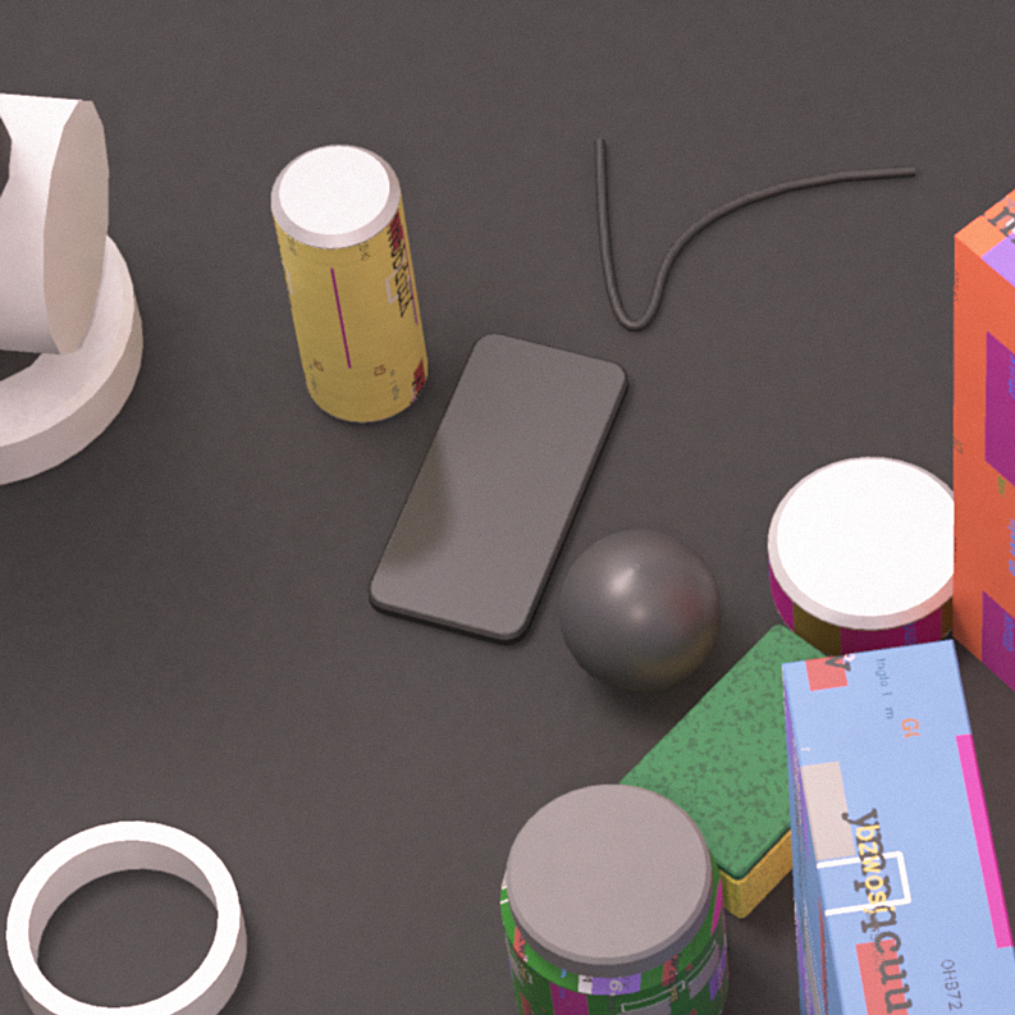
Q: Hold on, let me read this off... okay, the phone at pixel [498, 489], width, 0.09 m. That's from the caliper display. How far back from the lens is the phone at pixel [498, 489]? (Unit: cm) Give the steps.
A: Physical size = 9.0 cm (given)
Opposite edges: (423, 457), (574, 519)
Size in the image = sqrt((574 - 423)**2 + (519 - 457)**2) = 163 px
Focal length ~ 4690 px
Distance from the camera = focal length * physical size / size in the image = 4690 * 9.0 / 163 = 259.0 cm
